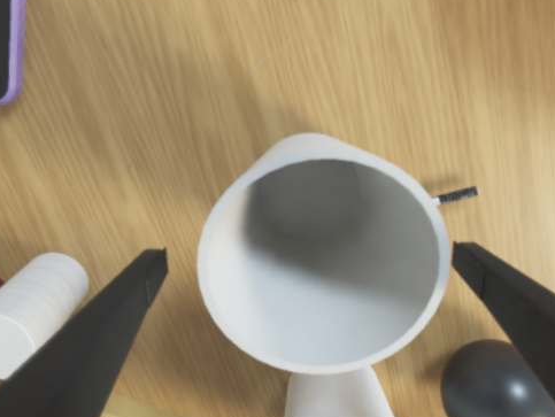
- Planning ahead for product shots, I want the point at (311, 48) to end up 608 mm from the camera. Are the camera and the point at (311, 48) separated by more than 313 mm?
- nope
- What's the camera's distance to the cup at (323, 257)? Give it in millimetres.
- approximately 194 mm
